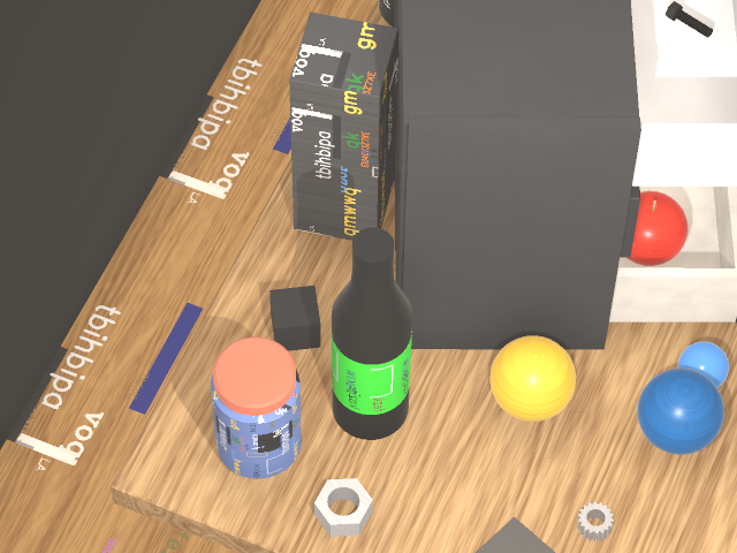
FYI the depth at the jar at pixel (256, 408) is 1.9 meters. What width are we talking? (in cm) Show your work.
Depth = 190.0 cm (your figure)
Endpoints: (214, 409), (300, 406)
Size in the image = sqrt((300 - 214)^2 + (409 - 406)^2) = 86 px
Focal length: about 2520 px
True size = depth * size in the image / focal length = 190.0 * 86 / 2520 = 6.5 cm
